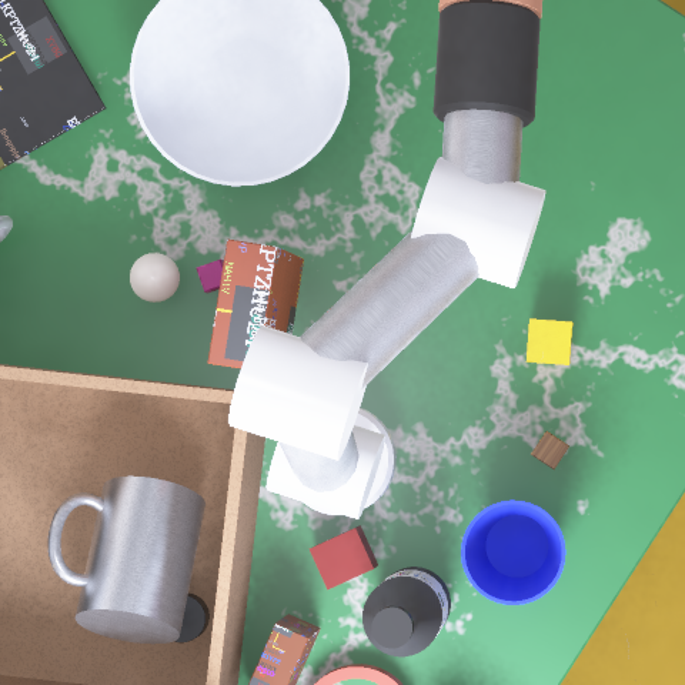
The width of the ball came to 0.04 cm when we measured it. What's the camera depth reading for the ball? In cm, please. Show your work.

0.04 cm can't be right, so I'll go by the picture.
Actual size ≈ 3.9 cm
Opposite edges: (137, 260), (172, 294)
Apparent size = √((172 − 137)² + (294 − 260)²) = 49 px
Focal length ≈ 2710 px
Depth = focal length × actual size ÷ apparent size = 2710 × 3.9 ÷ 49 = 215.7 cm
